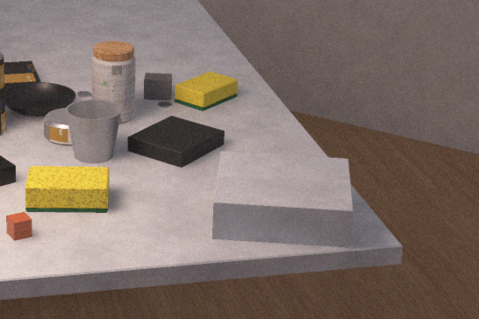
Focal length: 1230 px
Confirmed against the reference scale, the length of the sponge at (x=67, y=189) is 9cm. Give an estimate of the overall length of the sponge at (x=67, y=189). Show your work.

Real size ≈ 9.0 cm (your figure)
Answer: 9.0 cm
